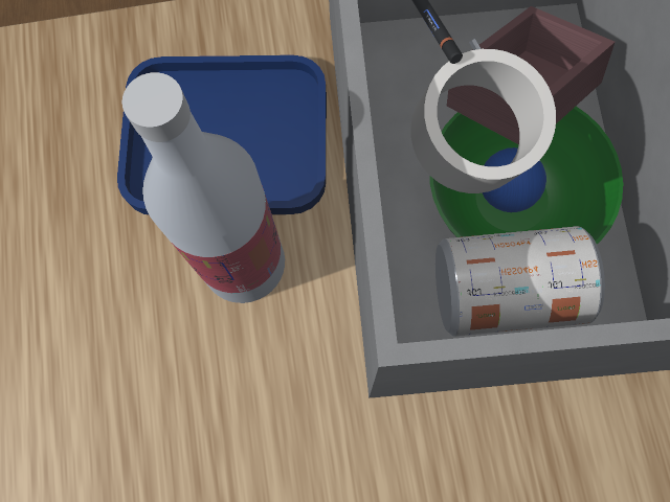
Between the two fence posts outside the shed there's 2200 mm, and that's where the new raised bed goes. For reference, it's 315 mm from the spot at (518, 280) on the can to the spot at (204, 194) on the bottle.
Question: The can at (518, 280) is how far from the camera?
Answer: 676 mm

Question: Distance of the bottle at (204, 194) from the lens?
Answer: 570 mm

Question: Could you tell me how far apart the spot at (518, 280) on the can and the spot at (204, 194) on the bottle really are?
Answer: 315 mm

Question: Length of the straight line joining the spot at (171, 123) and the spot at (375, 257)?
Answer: 190 mm

